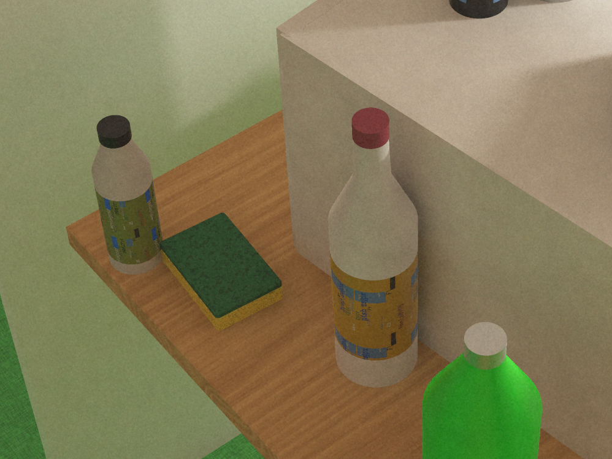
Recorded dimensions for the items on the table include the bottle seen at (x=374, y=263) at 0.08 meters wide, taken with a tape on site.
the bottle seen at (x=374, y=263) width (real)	0.08 meters.
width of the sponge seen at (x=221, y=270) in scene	0.08 meters.
